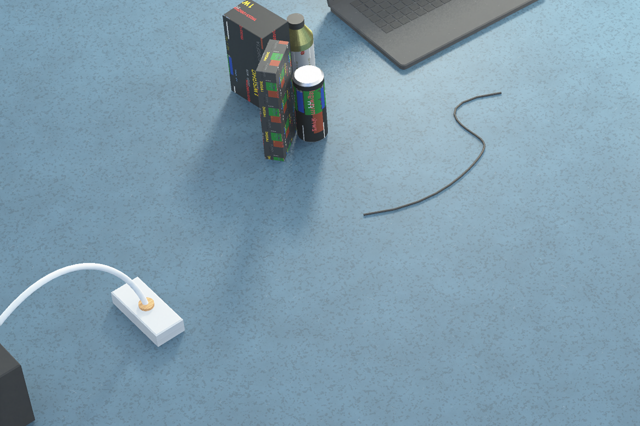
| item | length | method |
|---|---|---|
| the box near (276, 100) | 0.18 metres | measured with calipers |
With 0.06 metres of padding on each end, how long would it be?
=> That would be 0.3 metres.
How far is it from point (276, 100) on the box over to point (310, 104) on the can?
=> I get 0.07 metres.
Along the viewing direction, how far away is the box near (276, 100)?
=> 2.63 metres.
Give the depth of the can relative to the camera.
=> 2.68 metres from the camera.
